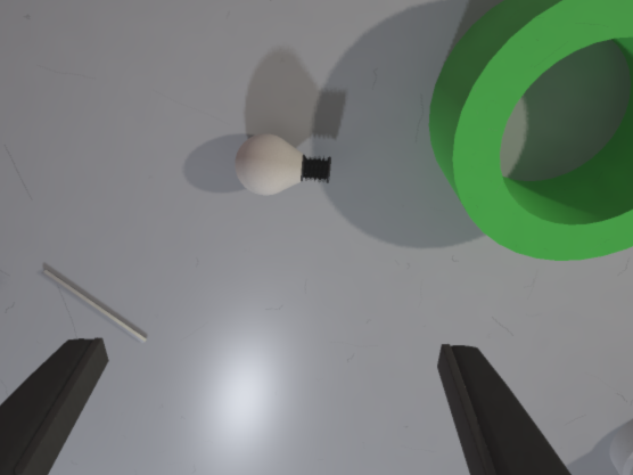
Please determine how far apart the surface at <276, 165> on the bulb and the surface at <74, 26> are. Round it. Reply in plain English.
The straight-line distance between the surface at <276, 165> on the bulb and the surface at <74, 26> is 11 cm.

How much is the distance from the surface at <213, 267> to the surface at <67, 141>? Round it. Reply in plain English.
The direct distance between the surface at <213, 267> and the surface at <67, 141> works out to 10 cm.

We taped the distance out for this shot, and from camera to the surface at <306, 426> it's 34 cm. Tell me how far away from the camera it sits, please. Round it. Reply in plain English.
The z-distance from the camera to the surface at <306, 426> is 34 cm.

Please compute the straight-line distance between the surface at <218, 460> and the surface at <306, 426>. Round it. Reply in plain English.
The straight-line distance between the surface at <218, 460> and the surface at <306, 426> is 8 cm.

